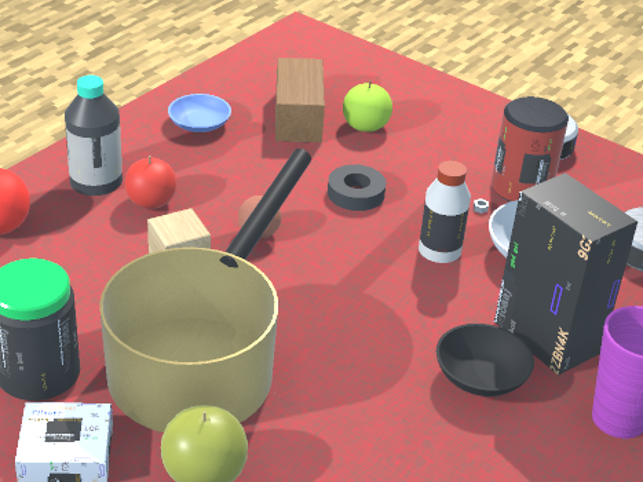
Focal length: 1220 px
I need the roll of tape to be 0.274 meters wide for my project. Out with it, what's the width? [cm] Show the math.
Depth ≈ 144.7 cm
Edges: (328, 187), (384, 187)
Size in pixels = 384 - 328 = 56 px
Real size = depth × size in pixels / focal length = 144.7 × 56 / 1220 = 6.6 cm
